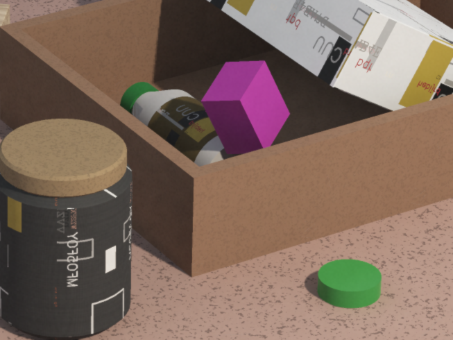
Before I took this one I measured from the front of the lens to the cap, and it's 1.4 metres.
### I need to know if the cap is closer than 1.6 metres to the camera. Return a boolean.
true

